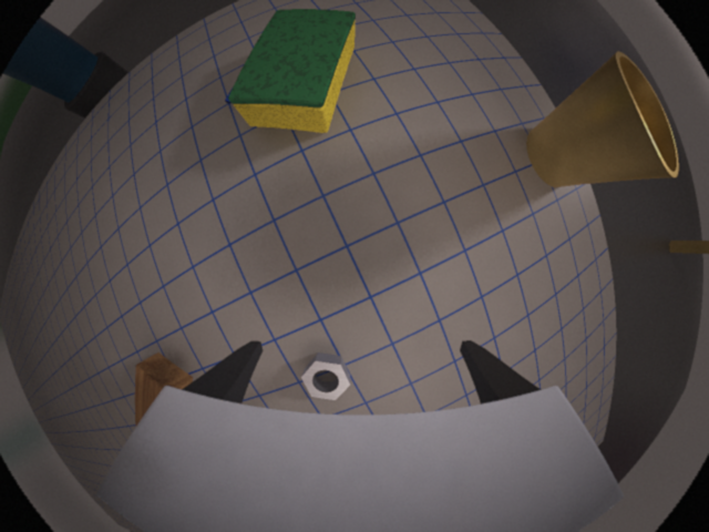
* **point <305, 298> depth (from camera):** 148 millimeters
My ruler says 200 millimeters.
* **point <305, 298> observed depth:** 200 millimeters
